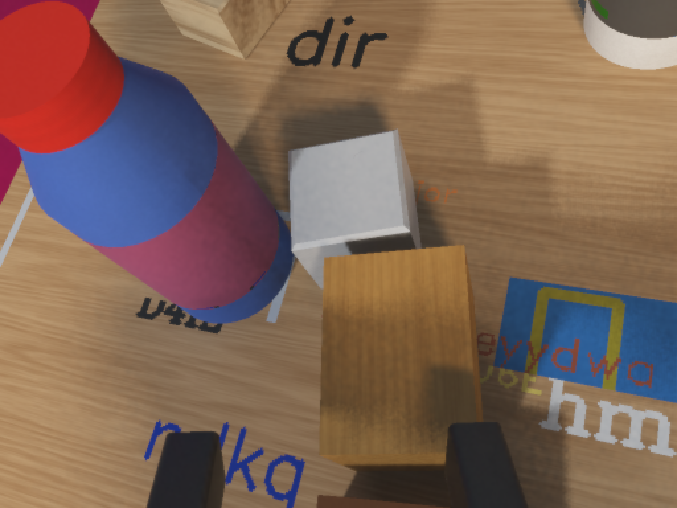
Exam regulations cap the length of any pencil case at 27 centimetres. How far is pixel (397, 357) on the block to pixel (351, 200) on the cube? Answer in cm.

5 cm

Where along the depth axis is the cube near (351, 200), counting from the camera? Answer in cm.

18.6 cm

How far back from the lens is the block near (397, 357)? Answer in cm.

15.9 cm

